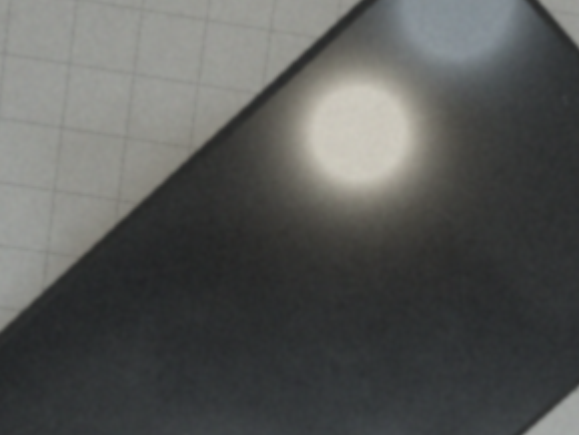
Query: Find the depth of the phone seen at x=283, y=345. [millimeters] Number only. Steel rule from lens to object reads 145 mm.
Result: 145
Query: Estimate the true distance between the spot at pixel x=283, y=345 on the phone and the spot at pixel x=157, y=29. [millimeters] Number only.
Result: 54
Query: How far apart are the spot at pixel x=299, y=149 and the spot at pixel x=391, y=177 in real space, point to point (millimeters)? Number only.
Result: 15
